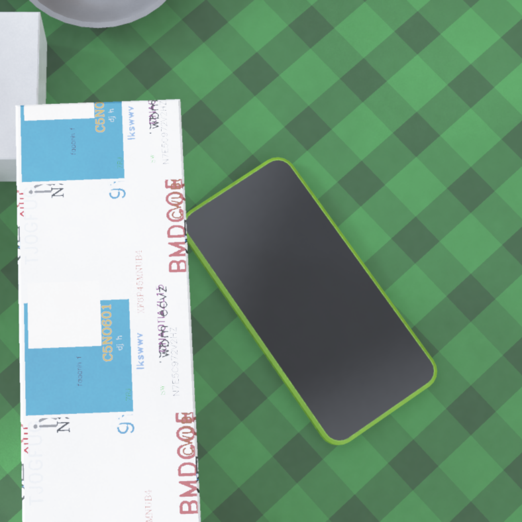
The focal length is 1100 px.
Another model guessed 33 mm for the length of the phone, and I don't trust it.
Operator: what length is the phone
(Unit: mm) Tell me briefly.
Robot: Probably 141 mm.
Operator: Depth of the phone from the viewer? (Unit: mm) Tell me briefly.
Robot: Maybe 559 mm.
